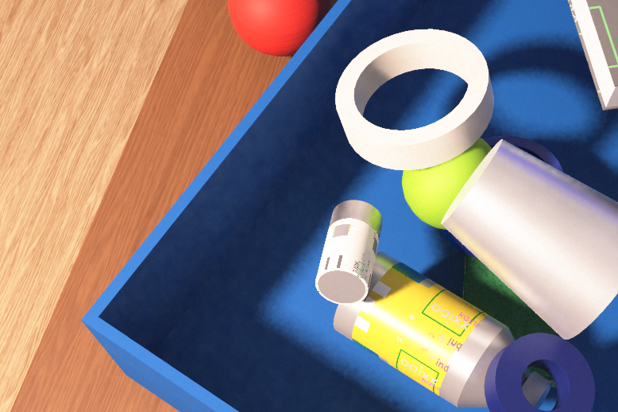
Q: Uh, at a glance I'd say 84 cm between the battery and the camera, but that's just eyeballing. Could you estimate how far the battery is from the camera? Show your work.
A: Actual size ≈ 3.2 cm
Endpoints: (324, 246), (374, 258)
Size in pixels = √((374 - 324)² + (258 - 246)²) = 51 px
Focal length ≈ 1150 px
Depth = focal length · actual size / size in pixels = 1150 · 3.2 / 51 = 72.2 cm
